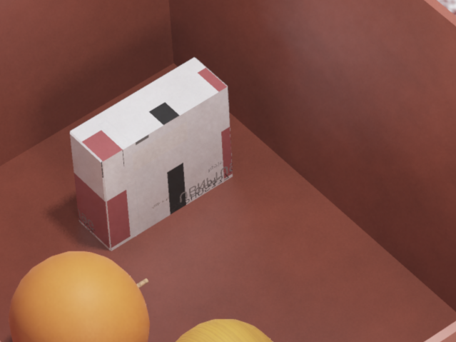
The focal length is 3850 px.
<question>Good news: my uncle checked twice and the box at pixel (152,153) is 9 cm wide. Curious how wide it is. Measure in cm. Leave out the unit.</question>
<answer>9</answer>
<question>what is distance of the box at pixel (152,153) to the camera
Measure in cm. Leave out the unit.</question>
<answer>195</answer>
